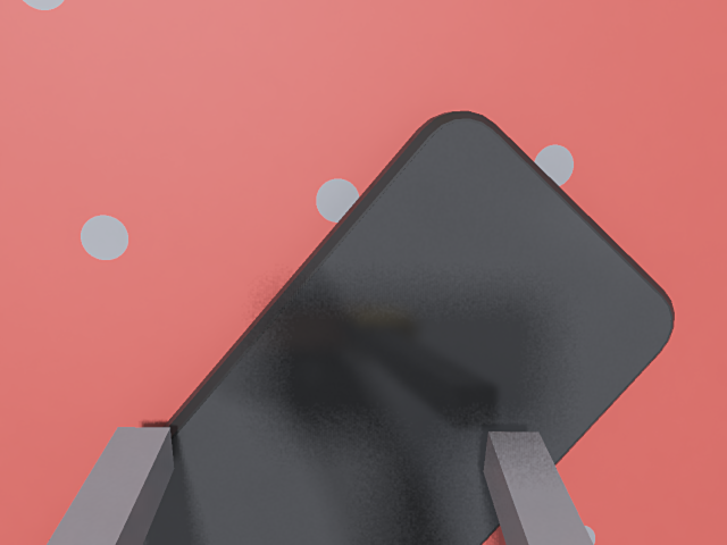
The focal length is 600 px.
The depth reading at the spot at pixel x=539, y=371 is 5 in.
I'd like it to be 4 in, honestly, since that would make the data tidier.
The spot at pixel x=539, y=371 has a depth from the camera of 5 in.
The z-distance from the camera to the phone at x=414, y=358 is 5 in.
